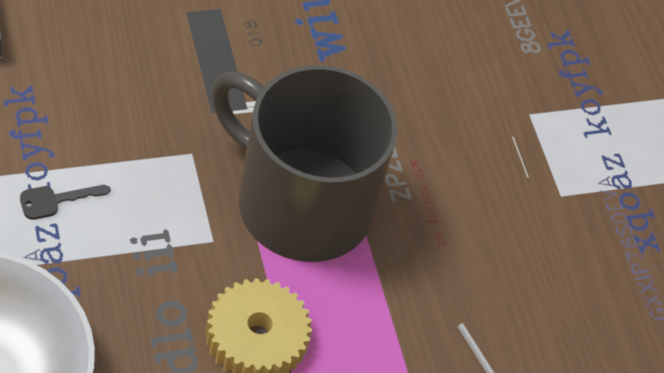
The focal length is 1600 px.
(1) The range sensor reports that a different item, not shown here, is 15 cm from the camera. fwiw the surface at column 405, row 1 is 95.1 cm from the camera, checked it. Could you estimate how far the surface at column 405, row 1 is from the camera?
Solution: 95.1 cm
